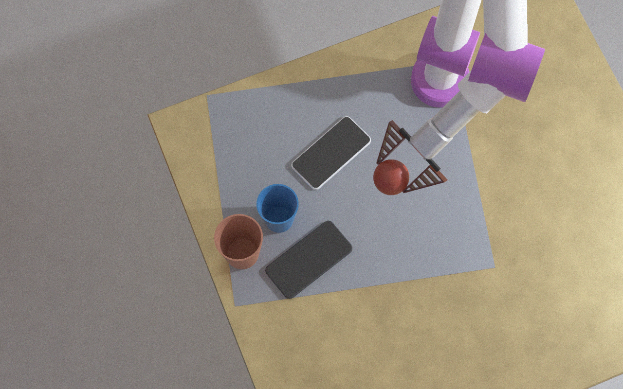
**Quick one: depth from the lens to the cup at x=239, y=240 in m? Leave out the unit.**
2.06

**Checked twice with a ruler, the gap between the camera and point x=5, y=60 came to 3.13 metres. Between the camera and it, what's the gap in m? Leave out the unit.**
3.13

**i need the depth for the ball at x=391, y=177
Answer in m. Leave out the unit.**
1.83

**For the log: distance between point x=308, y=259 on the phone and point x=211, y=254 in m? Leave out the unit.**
0.18

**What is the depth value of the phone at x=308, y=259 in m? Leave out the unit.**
2.13

